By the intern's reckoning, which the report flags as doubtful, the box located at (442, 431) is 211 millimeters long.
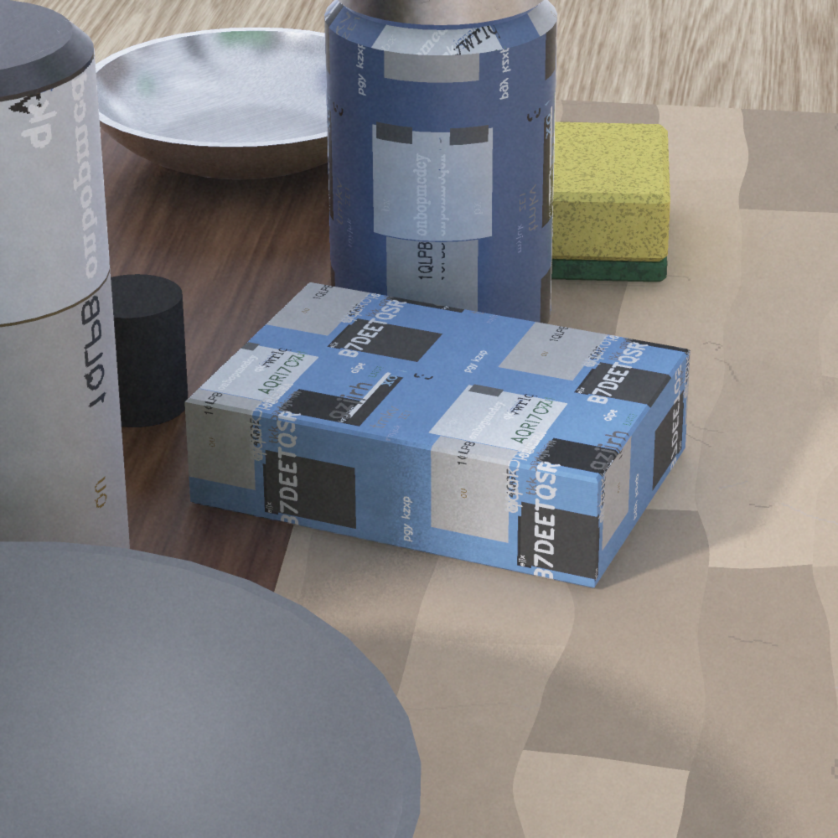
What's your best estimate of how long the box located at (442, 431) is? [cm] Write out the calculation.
Depth ≈ 59.9 cm
Opposite edges: (197, 390), (668, 473)
Size in the image = √((668 − 197)² + (473 − 390)²) = 478 px
Focal length ≈ 2490 px
Actual size = depth × size in the image / focal length = 59.9 × 478 / 2490 = 11.5 cm
